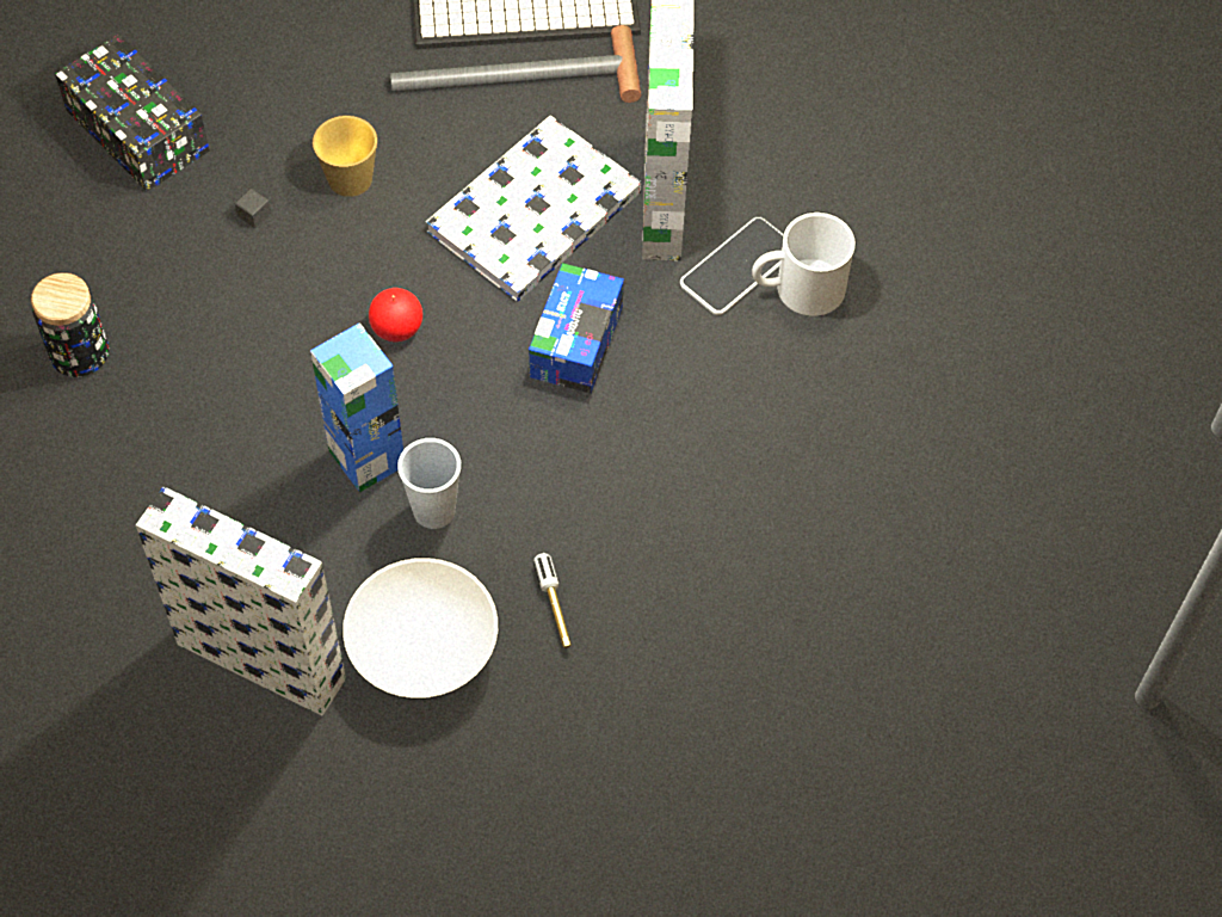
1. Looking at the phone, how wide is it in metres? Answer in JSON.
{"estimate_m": 0.07}
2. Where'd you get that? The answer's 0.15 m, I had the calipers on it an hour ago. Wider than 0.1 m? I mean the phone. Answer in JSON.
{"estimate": true}
